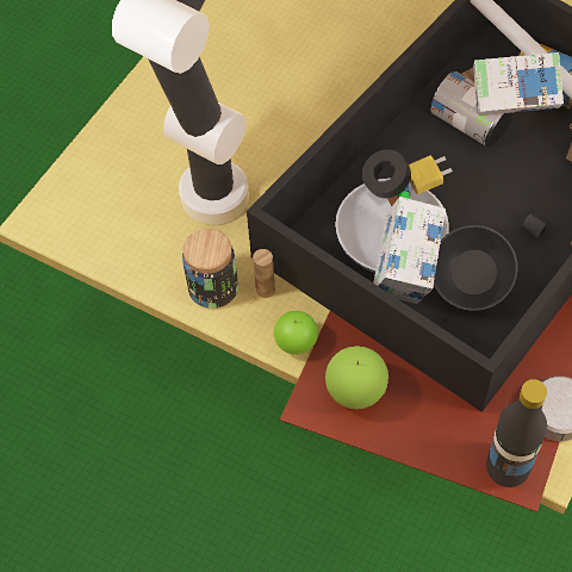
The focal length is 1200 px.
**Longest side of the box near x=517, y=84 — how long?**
0.12 m

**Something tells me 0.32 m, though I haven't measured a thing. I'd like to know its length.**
0.12 m

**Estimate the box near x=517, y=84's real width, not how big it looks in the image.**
0.08 m

